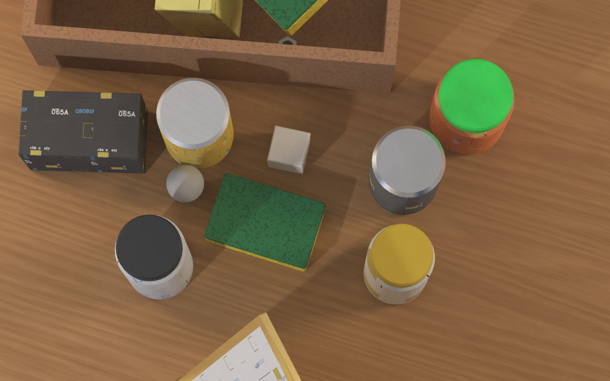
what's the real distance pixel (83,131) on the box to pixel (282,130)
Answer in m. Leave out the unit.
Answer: 0.21
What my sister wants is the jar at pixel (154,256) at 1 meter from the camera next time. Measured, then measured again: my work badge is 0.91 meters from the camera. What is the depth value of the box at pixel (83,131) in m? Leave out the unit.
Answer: 1.81
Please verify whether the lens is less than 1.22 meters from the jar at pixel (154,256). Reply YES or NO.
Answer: NO
